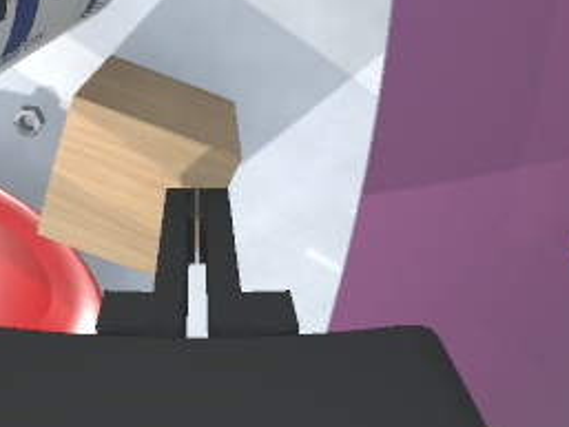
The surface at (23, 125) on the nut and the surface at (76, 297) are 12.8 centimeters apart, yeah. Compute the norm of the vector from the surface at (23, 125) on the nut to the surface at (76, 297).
12.8 centimeters
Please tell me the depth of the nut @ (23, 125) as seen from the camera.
24 centimeters
